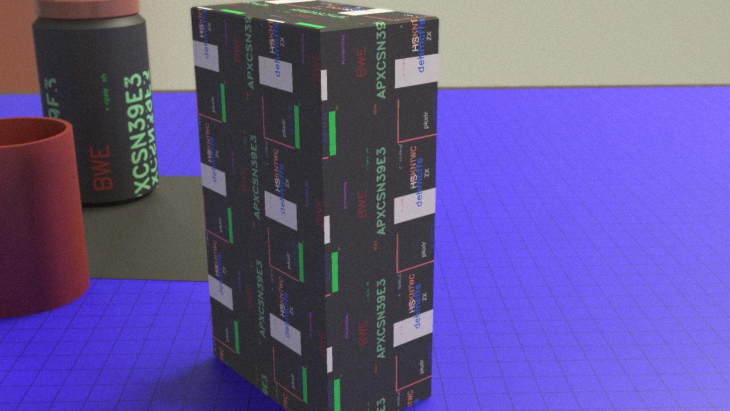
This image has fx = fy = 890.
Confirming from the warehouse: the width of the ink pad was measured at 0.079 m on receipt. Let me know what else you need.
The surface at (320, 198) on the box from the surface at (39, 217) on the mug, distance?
0.205 m

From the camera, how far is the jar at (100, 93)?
0.618 m

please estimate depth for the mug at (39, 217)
0.47 m

